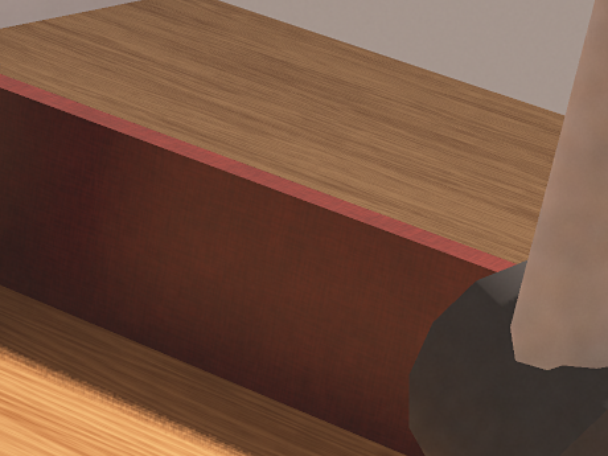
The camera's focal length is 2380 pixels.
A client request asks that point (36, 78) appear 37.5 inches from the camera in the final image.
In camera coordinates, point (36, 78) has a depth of 190.1 inches.
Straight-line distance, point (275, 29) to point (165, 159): 168 inches.
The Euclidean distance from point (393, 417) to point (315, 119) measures 145.3 inches.
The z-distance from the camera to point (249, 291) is 49.5 inches.
